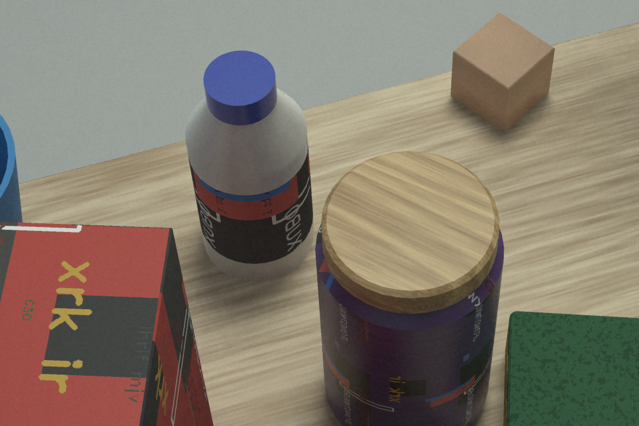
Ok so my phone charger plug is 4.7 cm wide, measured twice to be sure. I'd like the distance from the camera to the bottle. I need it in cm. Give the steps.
Actual size ≈ 5.2 cm
Edges: (190, 170), (308, 160)
Size in the image = √((308 − 190)² + (170 − 160)²) = 118 px
Focal length ≈ 1490 px
Distance from the camera = focal length × actual size ÷ size in the image = 1490 × 5.2 ÷ 118 = 65.7 cm
